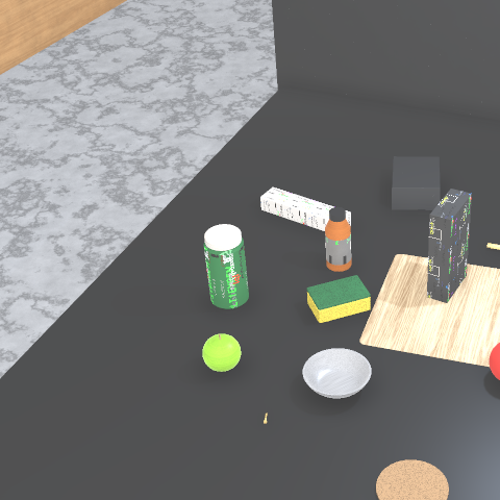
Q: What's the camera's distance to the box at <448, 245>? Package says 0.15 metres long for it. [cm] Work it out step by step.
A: Real size = 15.0 cm (from the question)
Endpoints: (444, 301), (451, 189)
Size in pixels = √((451 − 444)² + (301 − 189)²) = 112 px
Focal length ≈ 980 px
Depth = focal length × real size / size in pixels = 980 × 15.0 / 112 = 131.2 cm
